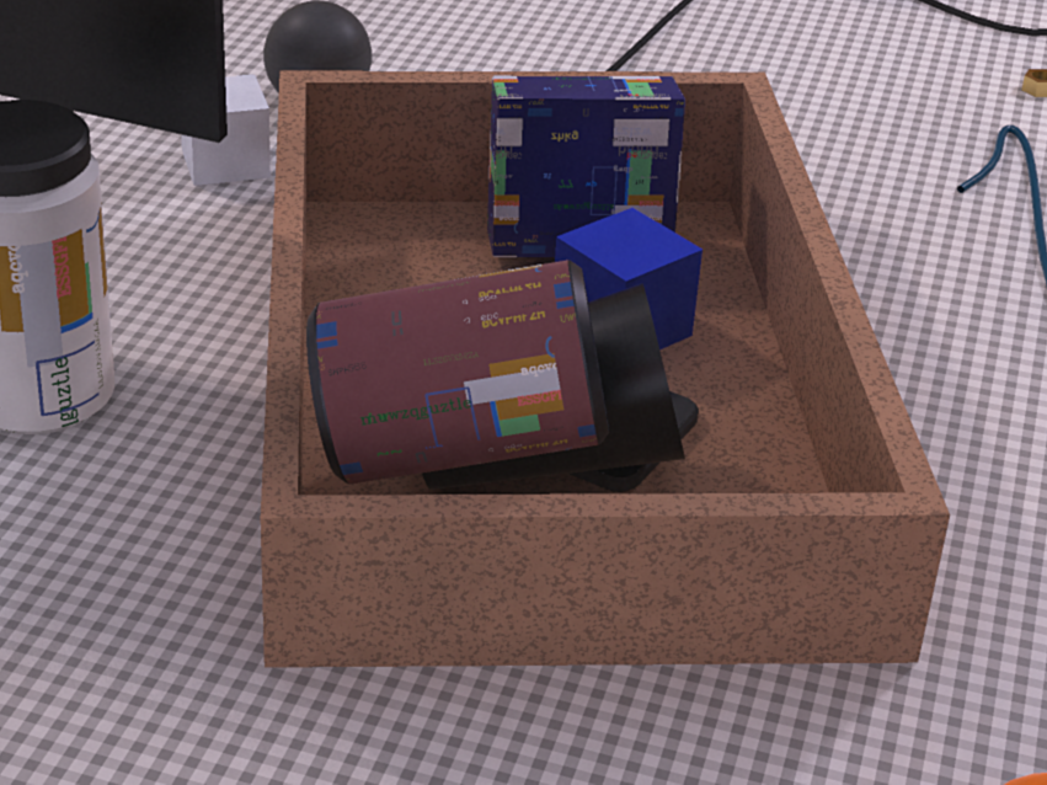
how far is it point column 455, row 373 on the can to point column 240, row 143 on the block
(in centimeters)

37.8 cm

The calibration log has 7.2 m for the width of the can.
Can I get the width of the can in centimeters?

Roughly 7.2 cm. The 7.2 m figure must have the wrong number or unit.

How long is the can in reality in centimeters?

10.9 cm

